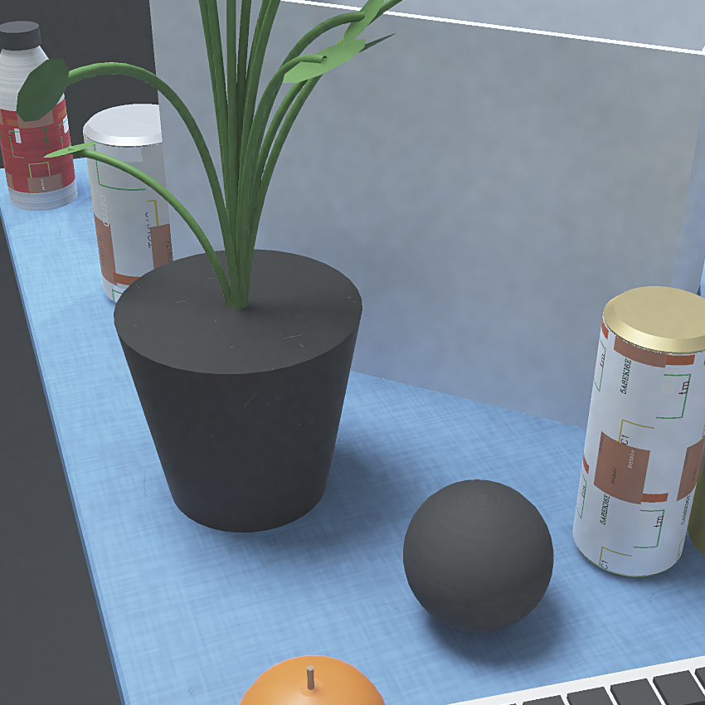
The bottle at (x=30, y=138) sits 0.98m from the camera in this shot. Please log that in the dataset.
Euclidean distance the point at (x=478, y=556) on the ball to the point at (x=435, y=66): 0.29m.
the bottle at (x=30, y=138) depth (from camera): 0.98m.
